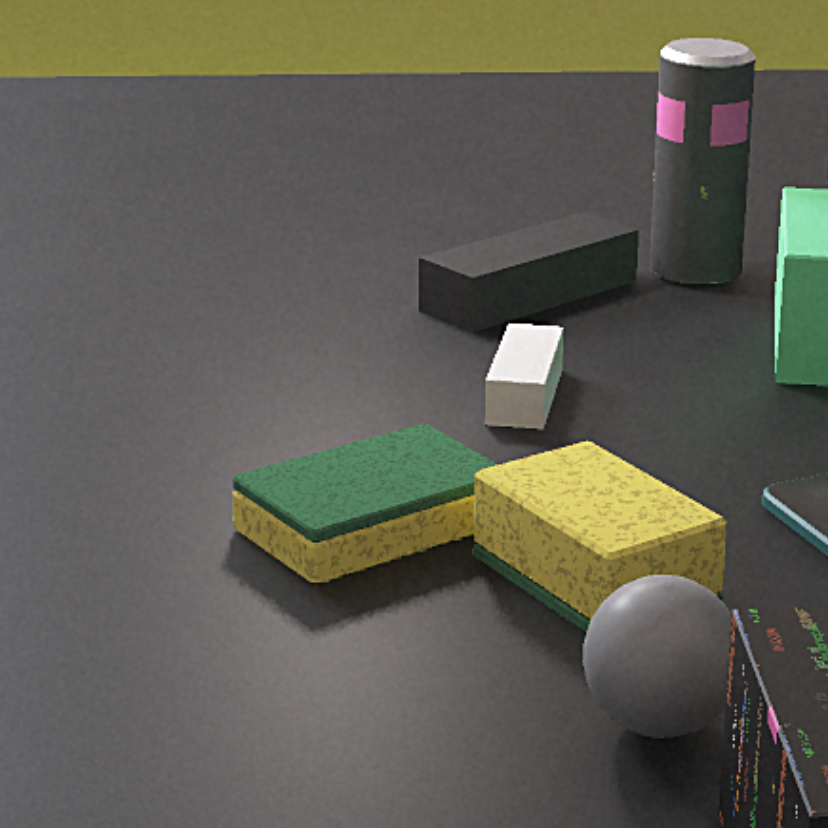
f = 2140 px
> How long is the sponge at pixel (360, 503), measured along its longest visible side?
about 97 millimeters
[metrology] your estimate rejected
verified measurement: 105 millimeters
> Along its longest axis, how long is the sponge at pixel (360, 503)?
105 millimeters
